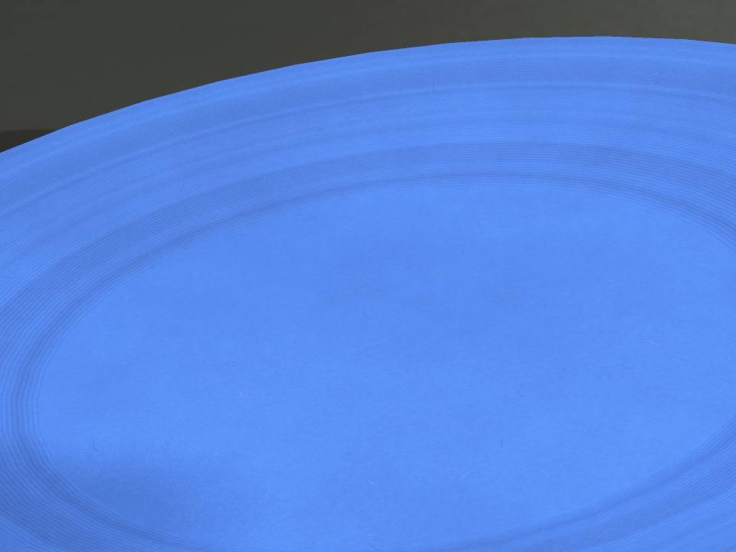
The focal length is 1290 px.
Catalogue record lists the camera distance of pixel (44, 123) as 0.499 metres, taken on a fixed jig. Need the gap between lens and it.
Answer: The range from the camera to pixel (44, 123) is 0.499 metres.
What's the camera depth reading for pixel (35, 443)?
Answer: The scene depth at pixel (35, 443) is 0.269 metres.
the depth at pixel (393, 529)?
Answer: The depth of pixel (393, 529) is 0.227 metres.
